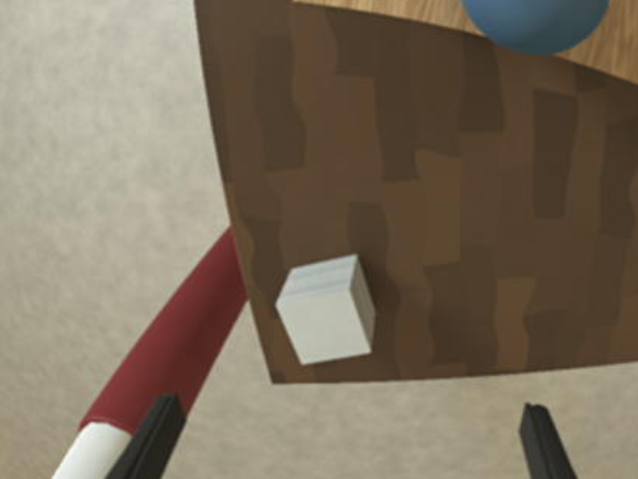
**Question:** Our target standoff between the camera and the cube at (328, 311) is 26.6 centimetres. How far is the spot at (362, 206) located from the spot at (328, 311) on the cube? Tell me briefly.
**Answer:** Close to 6.4 centimetres.

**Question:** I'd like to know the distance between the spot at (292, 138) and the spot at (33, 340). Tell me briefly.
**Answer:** It's about 183.6 centimetres.

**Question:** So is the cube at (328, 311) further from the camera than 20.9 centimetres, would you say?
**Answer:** yep

